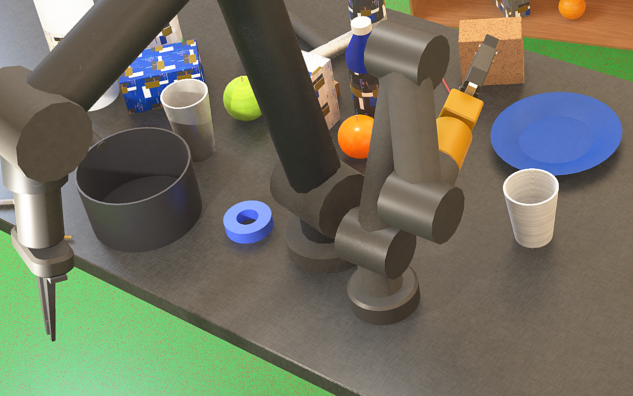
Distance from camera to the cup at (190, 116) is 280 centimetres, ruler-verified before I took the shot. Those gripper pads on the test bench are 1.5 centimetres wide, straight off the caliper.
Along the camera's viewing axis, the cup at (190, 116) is 280 centimetres out.
